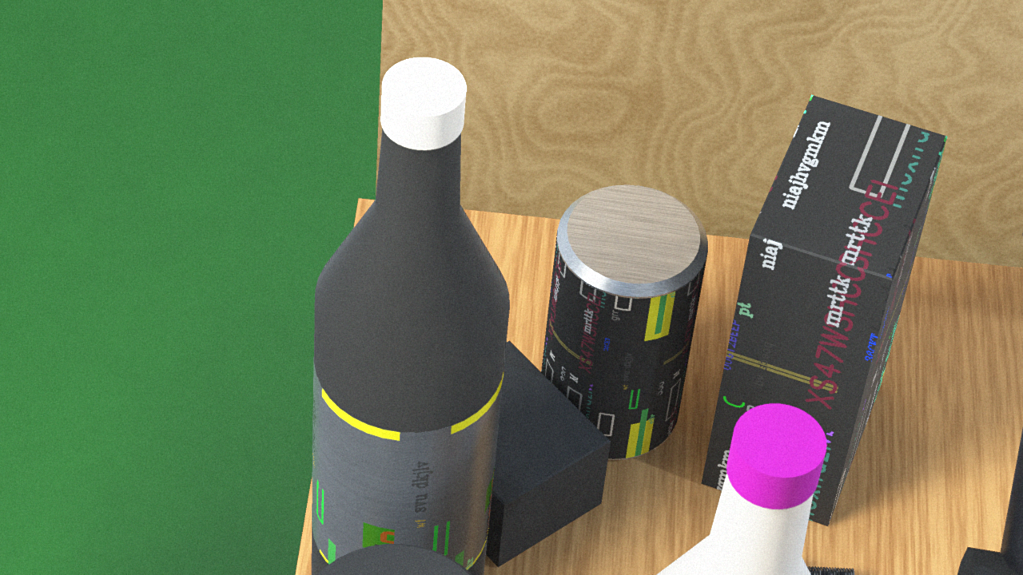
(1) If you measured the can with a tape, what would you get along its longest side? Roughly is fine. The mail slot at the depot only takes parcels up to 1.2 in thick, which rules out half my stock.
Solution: The longest visible dimension of the can is 5 in.
